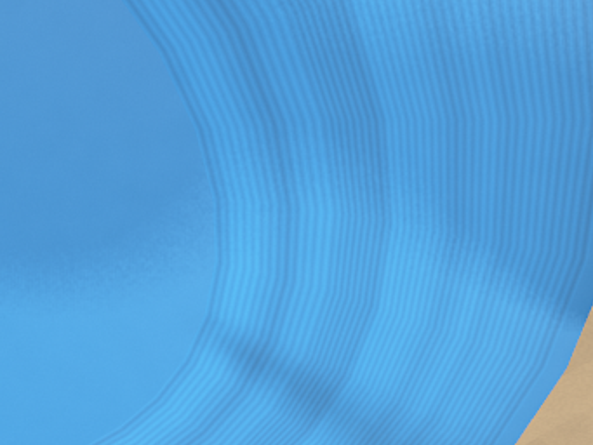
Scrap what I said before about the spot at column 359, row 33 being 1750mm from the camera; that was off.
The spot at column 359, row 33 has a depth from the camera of 96mm.
